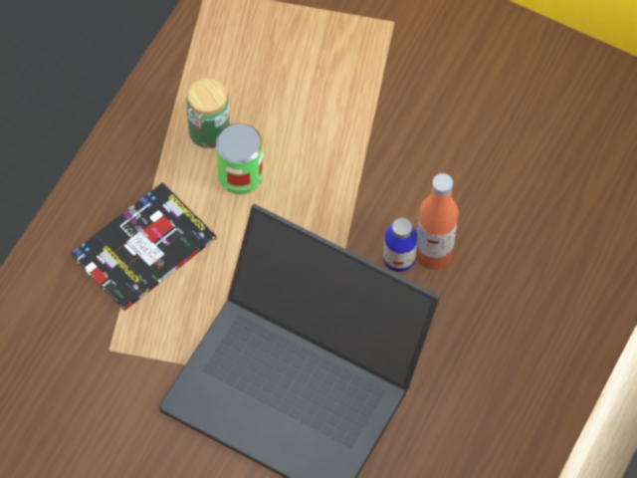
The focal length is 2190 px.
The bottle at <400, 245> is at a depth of 3.42 m.
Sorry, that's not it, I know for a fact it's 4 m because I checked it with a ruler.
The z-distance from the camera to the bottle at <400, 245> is 4 m.
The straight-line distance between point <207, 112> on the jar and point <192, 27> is 0.31 m.
